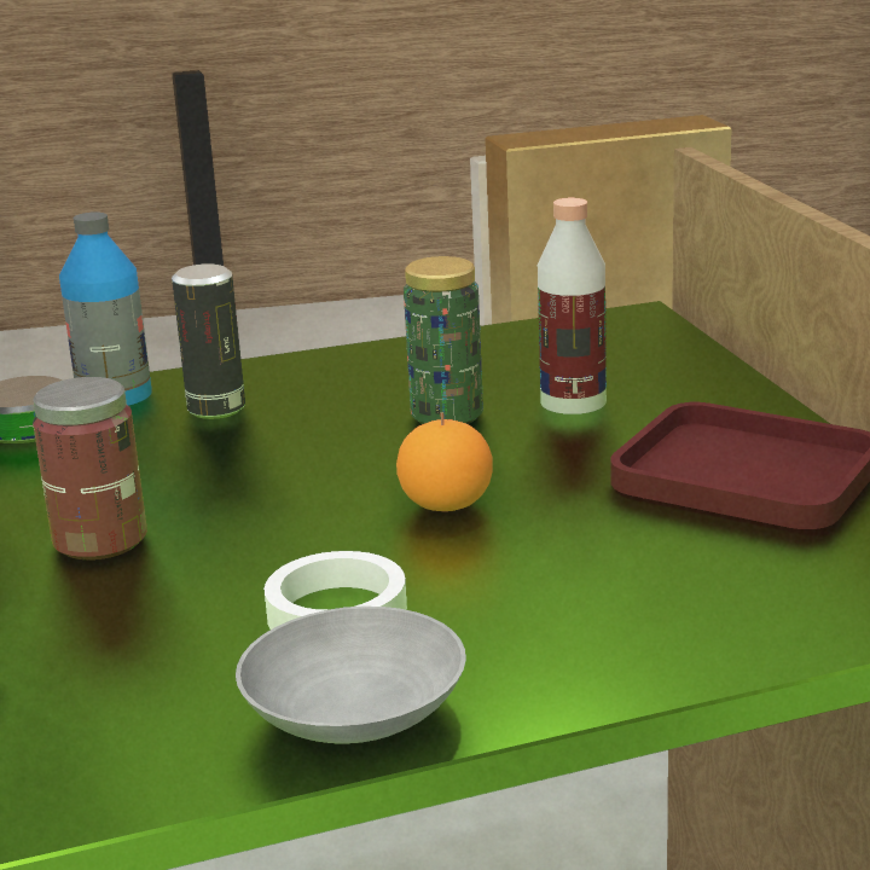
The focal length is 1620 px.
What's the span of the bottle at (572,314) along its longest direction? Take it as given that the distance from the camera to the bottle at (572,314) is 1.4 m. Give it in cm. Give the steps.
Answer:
Distance: about 140.0 cm (as stated)
Endpoints: (570, 198), (573, 413)
Size in the image = sqrt((573 - 570)^2 + (413 - 198)^2) = 215 px
True size = distance * size in the image / focal length = 140.0 * 215 / 1620 = 18.6 cm
